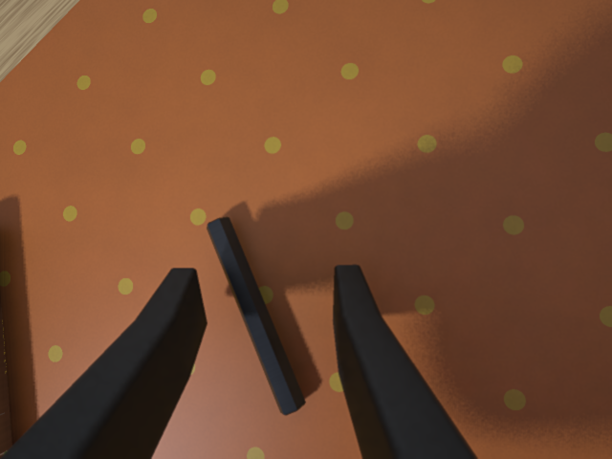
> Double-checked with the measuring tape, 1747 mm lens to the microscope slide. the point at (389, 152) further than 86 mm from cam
yes
